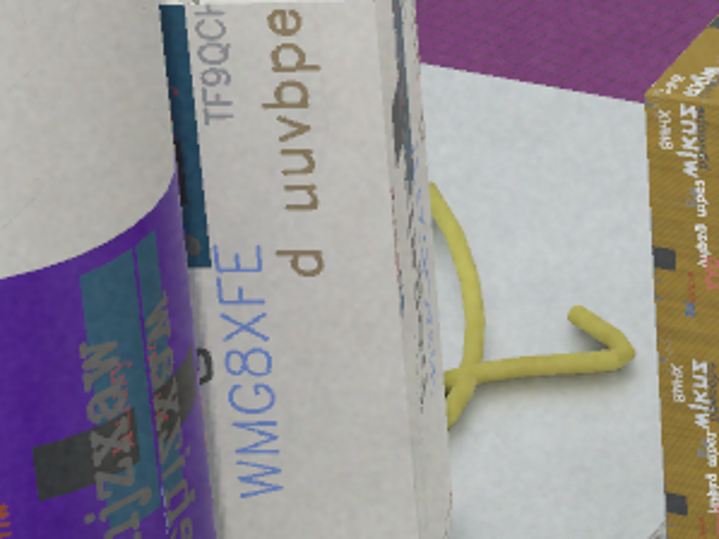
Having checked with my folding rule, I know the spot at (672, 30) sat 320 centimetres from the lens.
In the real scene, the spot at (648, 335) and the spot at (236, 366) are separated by 20.5 centimetres, point to point.
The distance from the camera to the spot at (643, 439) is 114.2 centimetres.
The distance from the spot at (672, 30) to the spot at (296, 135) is 223.3 centimetres.
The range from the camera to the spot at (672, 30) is 320 centimetres.
